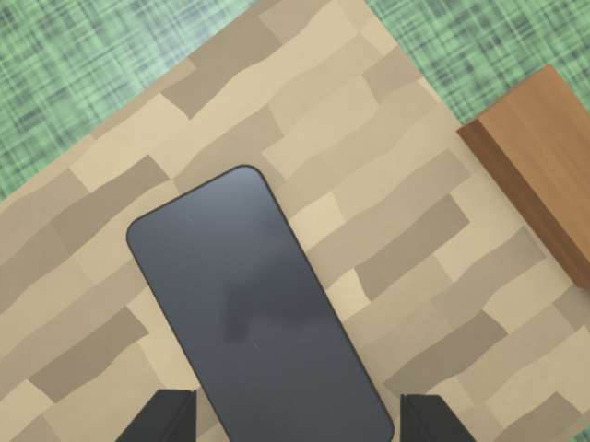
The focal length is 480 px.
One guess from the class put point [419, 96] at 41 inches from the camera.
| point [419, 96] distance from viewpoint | 9.6 inches |
